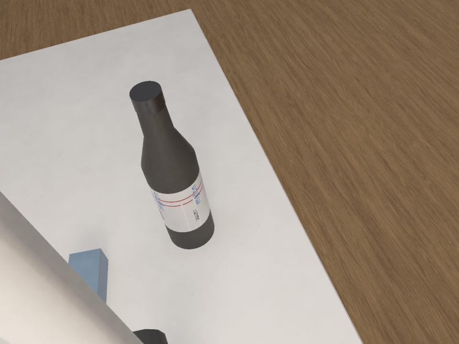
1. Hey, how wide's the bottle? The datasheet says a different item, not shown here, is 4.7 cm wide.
Around 5.8 cm across.
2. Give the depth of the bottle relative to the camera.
45.1 cm or so.
